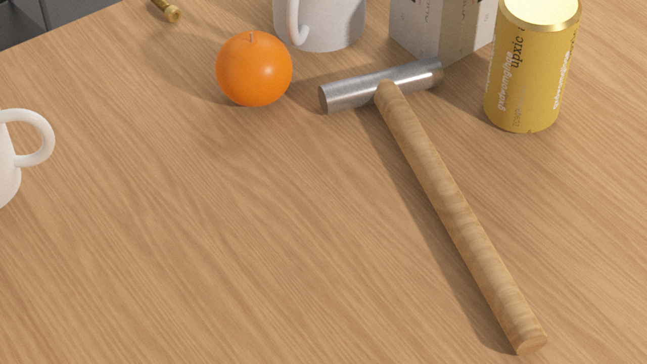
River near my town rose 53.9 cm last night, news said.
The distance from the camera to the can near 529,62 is 83.9 cm.
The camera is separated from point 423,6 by 92 cm.
